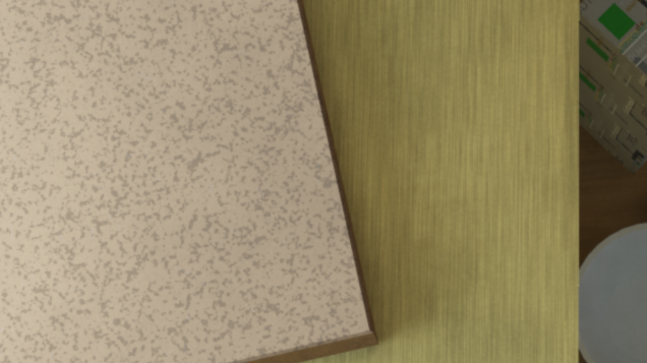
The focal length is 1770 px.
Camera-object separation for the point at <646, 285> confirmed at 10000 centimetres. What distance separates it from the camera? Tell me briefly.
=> Roughly 91.6 centimetres. The 10000 centimetres figure must have the wrong number or unit.
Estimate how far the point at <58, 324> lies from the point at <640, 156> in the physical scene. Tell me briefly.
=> It comes to 48.7 centimetres.
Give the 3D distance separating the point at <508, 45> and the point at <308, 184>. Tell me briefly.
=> Just about 8.4 centimetres.
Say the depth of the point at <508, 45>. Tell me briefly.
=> It's roughly 50.2 centimetres from the lens.
